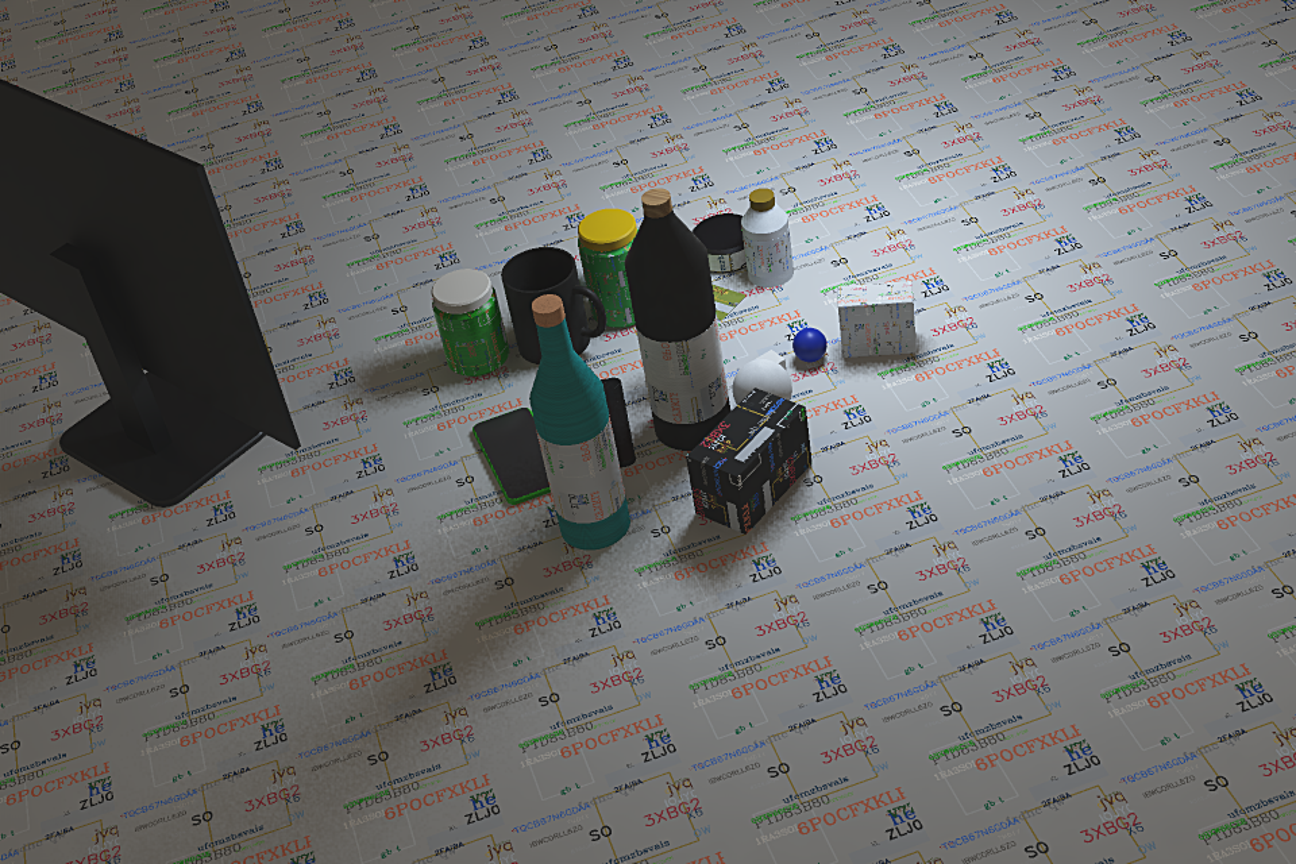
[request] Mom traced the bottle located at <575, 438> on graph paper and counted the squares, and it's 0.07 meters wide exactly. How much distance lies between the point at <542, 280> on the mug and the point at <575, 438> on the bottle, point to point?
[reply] 0.39 meters.
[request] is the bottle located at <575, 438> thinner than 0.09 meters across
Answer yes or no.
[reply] Yes.
